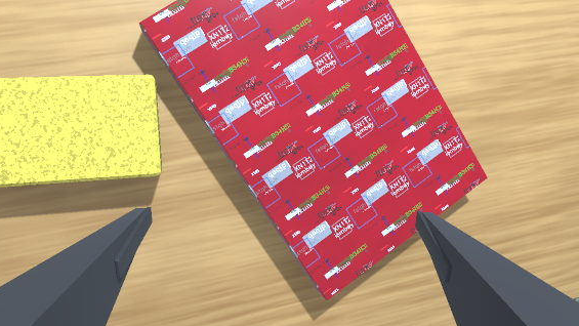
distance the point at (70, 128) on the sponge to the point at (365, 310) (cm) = 25.9
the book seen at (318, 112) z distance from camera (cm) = 32.6
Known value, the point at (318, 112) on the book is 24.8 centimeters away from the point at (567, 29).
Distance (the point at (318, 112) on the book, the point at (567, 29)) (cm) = 24.8
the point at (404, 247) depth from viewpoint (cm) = 37.8
